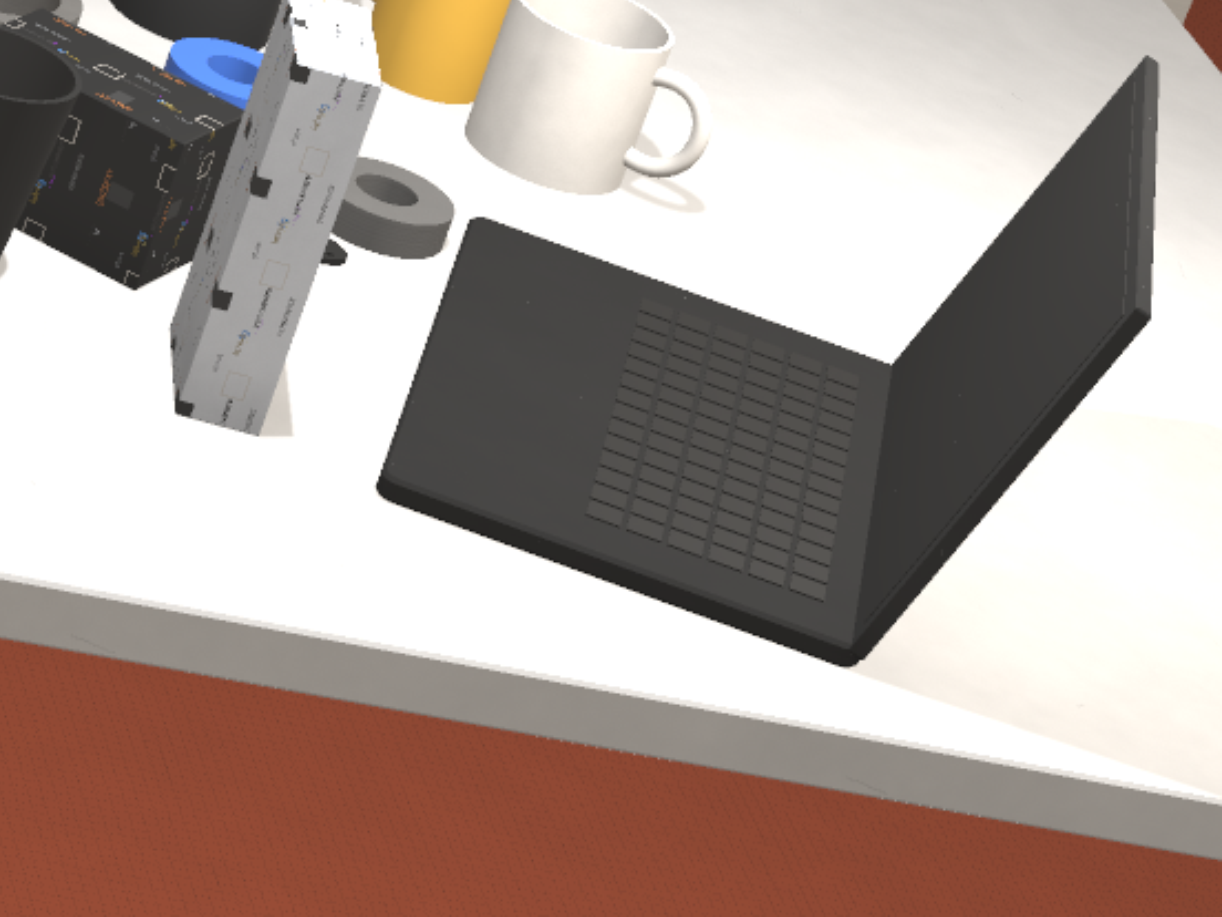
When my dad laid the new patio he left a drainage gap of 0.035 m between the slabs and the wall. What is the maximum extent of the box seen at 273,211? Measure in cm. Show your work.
Depth ≈ 252.0 cm
Opposite edges: (202, 420), (345, 3)
Apparent size = √((345 - 202)² + (420 - 3)²) = 441 px
Focal length ≈ 5710 px
Physical size = depth · apparent size / focal length = 252.0 · 441 / 5710 = 19.5 cm
